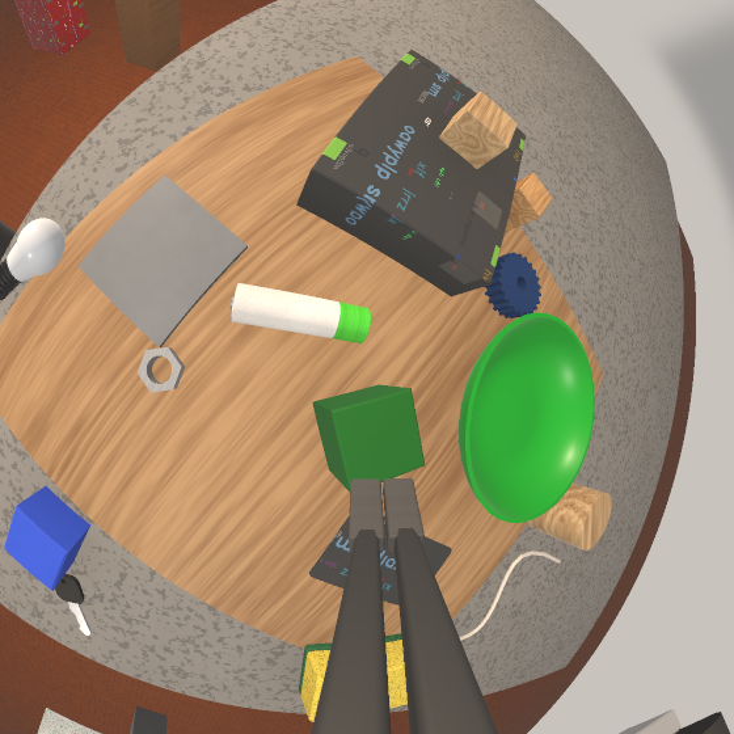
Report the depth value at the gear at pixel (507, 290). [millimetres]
194
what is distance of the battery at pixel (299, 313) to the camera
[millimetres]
143
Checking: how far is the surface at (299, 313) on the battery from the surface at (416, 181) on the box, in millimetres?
88
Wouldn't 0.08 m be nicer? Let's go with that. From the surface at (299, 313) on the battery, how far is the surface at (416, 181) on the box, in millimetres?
88
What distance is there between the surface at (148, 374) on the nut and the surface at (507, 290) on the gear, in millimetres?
209
